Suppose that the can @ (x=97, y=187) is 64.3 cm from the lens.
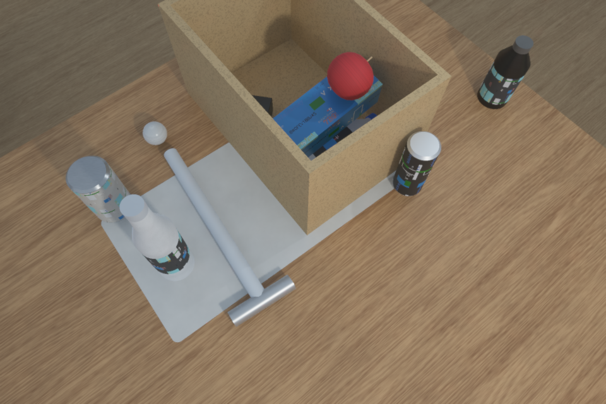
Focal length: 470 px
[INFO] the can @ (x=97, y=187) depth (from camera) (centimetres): 64.3
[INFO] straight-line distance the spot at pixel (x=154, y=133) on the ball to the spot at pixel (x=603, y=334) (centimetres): 73.5
